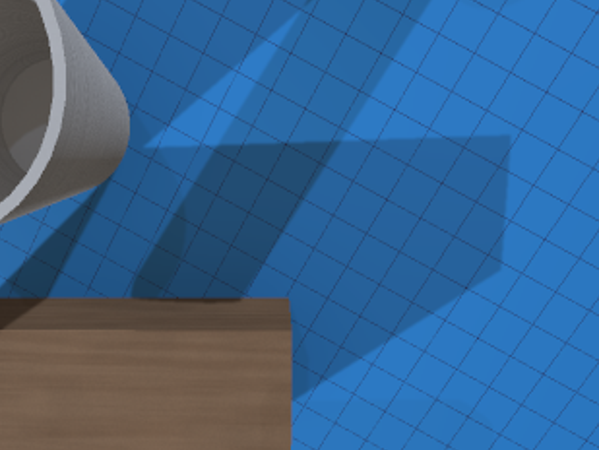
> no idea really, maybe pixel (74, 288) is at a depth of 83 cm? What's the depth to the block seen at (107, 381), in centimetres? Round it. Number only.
19
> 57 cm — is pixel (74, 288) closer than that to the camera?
yep
